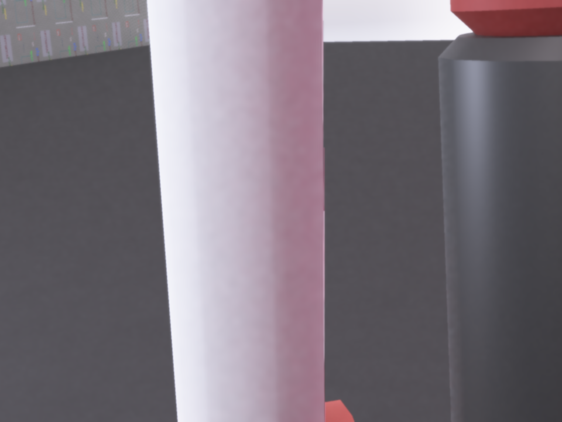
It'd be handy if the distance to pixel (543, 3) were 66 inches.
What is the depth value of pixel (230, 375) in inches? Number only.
15.6
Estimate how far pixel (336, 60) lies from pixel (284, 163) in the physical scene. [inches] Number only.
154.4
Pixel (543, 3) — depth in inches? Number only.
4.2
